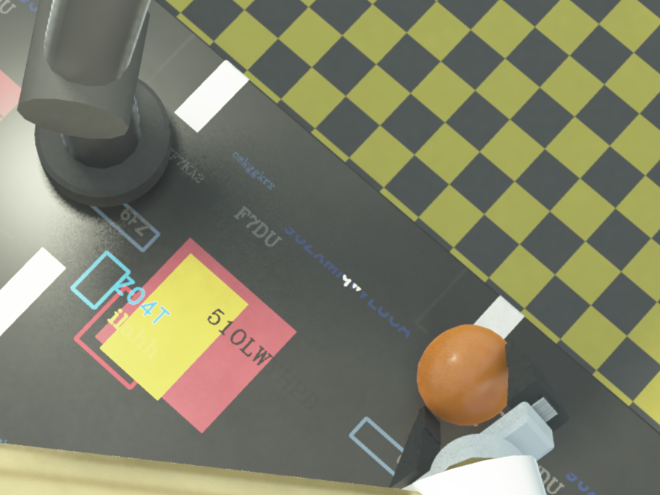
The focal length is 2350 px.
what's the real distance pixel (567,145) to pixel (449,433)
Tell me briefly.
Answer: The segment joining pixel (567,145) and pixel (449,433) has a length of 0.97 m.
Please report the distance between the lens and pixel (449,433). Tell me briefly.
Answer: The camera is separated from pixel (449,433) by 1.84 m.
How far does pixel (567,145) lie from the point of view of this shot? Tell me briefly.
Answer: The distance from the camera to pixel (567,145) is 2.76 m.
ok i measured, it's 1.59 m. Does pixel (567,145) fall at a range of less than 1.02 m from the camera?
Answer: Nope
